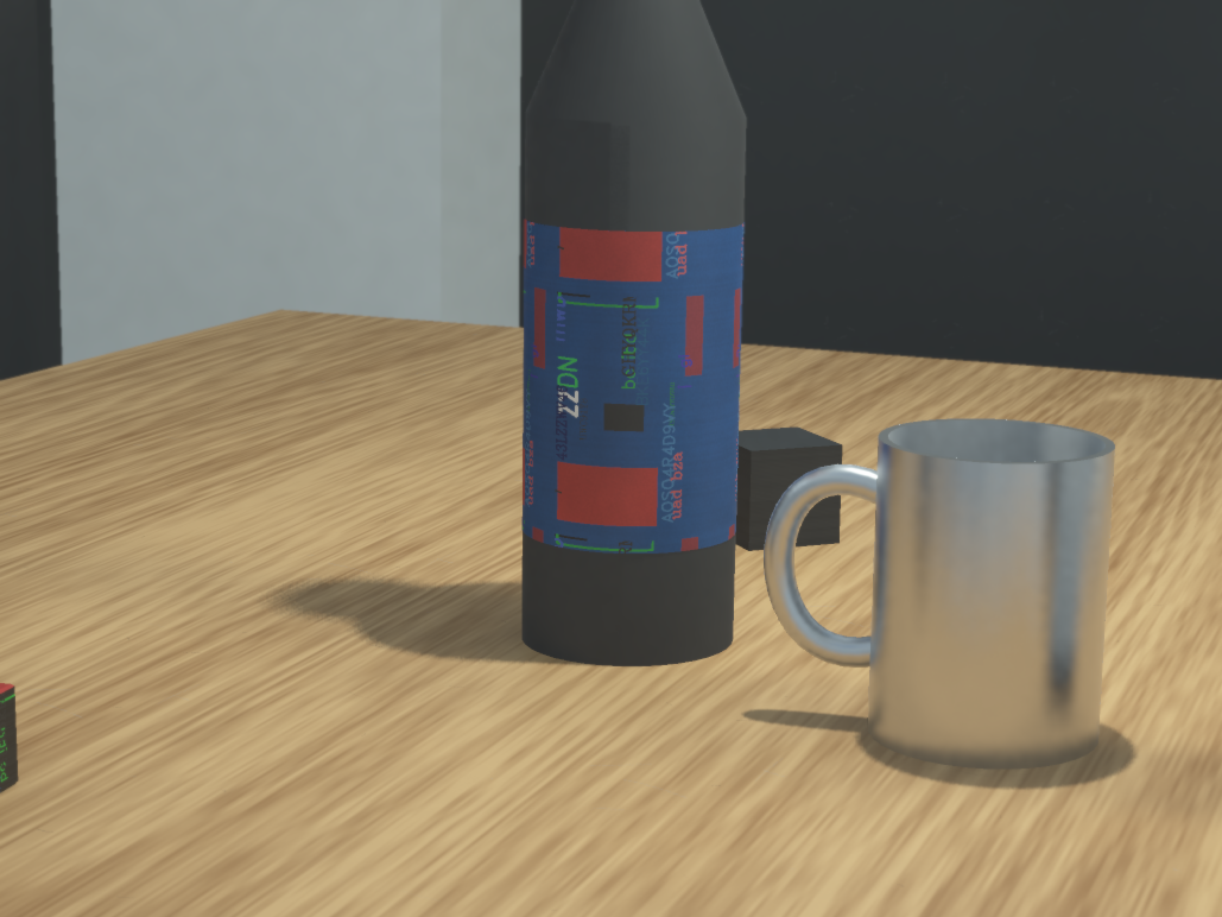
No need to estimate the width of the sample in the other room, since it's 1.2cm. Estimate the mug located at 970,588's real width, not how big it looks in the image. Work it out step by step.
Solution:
Depth ≈ 77.2 cm
Edge pixels: (765, 580), (1106, 600)
Apparent size = √((1106 - 765)² + (600 - 580)²) = 342 px
Focal length ≈ 2460 px
Actual size = depth × apparent size / focal length = 77.2 × 342 / 2460 = 10.7 cm
